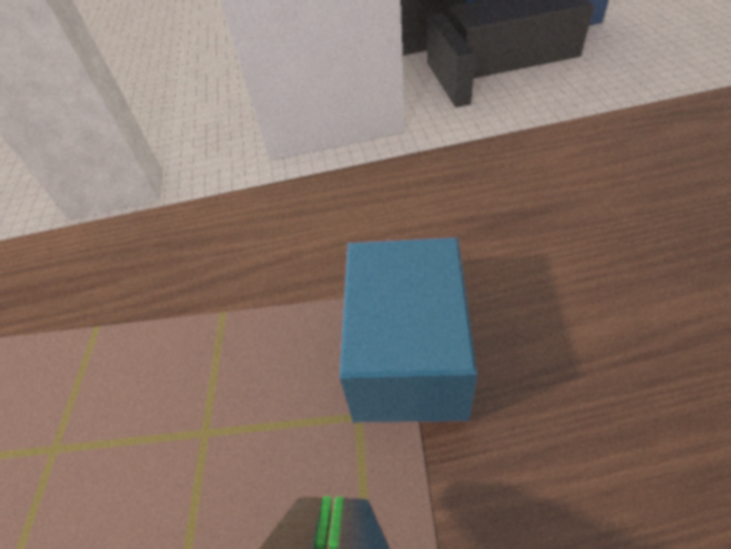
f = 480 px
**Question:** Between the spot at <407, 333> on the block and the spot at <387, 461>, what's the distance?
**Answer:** About 4.5 centimetres

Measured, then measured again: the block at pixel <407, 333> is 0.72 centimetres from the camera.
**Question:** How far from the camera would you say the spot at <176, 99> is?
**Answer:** About 208.7 centimetres

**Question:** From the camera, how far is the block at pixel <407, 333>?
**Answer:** 0.72 centimetres can't be right. It looks like about 14.6 centimetres.

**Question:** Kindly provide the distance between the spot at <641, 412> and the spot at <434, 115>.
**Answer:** About 179.2 centimetres

